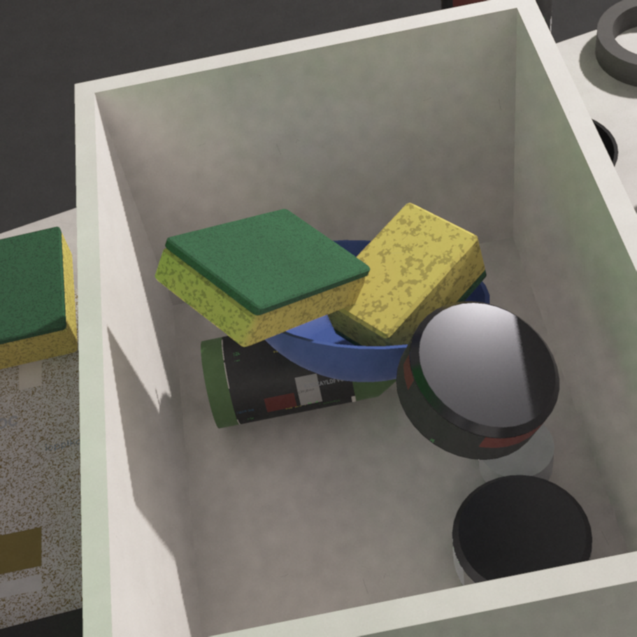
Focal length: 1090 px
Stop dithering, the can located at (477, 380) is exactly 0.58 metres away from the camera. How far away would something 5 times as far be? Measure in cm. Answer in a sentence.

Going by the figure you gave, it's 290 centimetres.

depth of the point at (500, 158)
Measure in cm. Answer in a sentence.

That's 79.7 centimetres.

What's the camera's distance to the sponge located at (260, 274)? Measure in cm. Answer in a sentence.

That's 58.3 centimetres.

